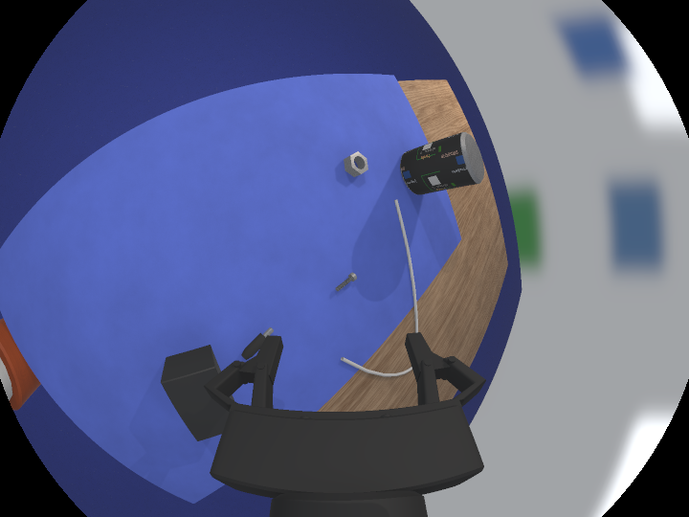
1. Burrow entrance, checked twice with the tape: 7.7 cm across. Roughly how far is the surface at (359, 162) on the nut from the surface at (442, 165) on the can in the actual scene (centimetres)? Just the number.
10.9
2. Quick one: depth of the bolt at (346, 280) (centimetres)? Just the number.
25.1
